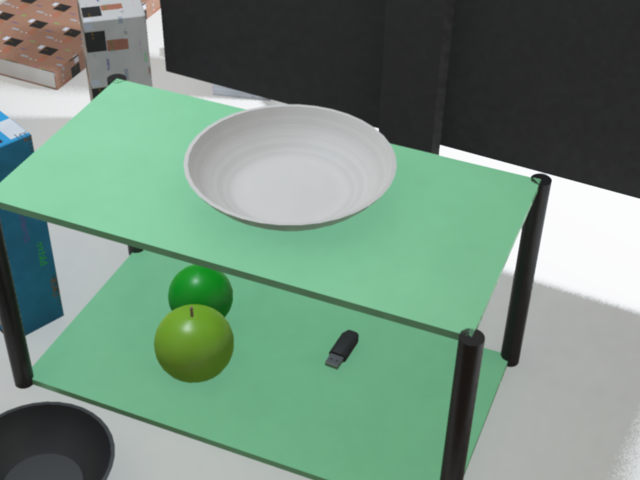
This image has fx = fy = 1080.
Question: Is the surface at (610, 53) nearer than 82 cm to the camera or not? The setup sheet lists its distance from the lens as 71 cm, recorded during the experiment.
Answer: yes

